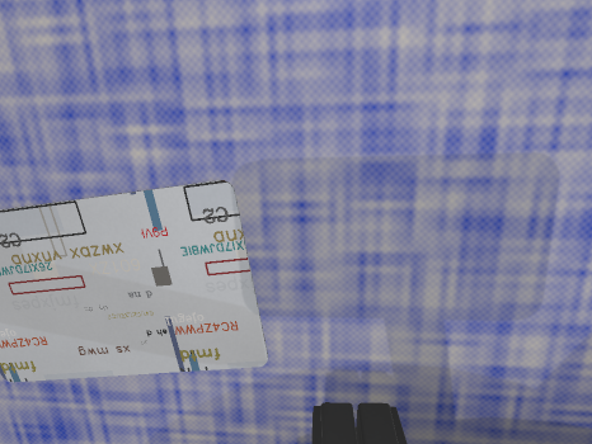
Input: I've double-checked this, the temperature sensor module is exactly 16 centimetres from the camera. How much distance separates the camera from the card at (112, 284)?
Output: The depth is 12.4 centimetres.
